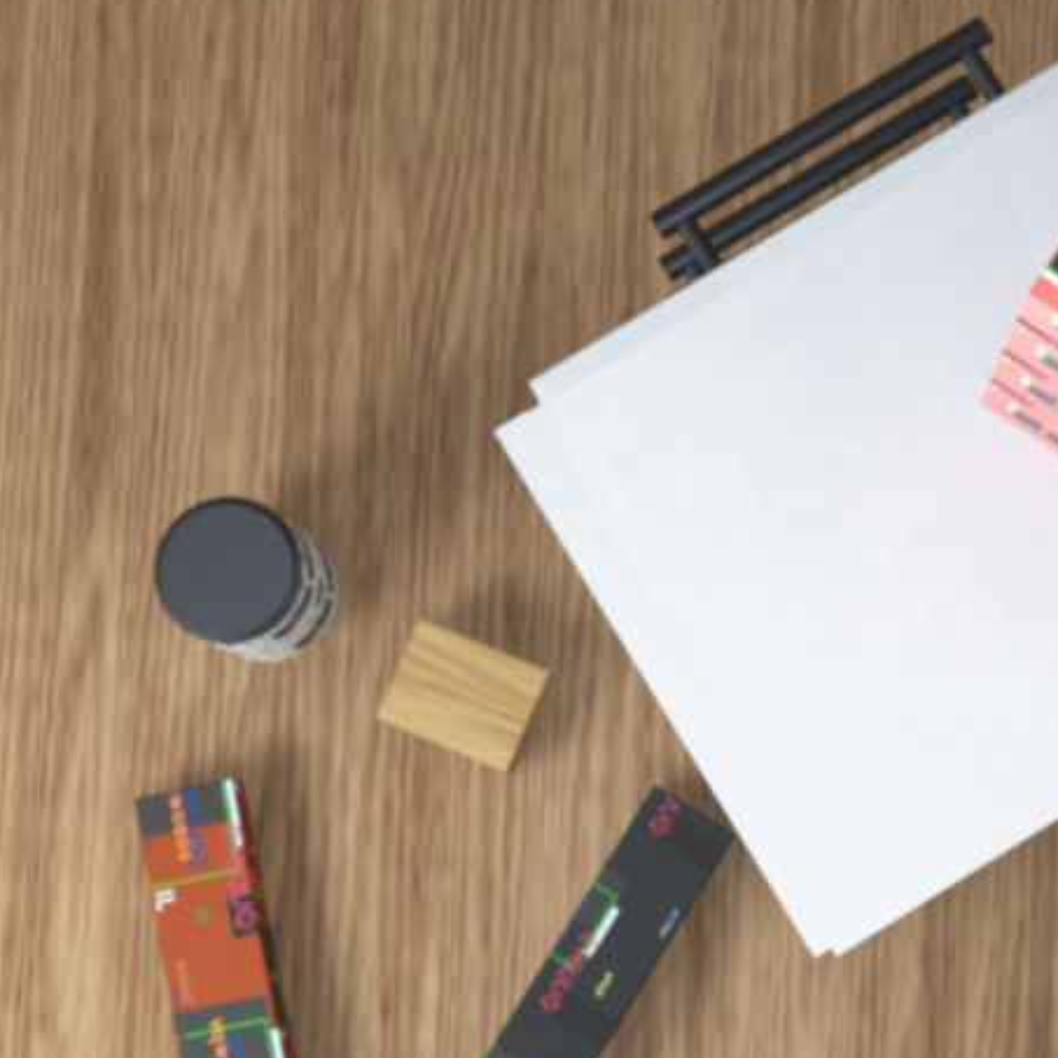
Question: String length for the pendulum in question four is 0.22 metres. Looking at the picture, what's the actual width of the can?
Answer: roughly 0.06 metres

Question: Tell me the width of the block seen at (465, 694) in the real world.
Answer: It's about 0.07 metres across.

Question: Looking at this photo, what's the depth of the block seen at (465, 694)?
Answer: Estimated at 1.52 metres.

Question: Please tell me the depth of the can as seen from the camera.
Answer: It's 1.43 metres away.

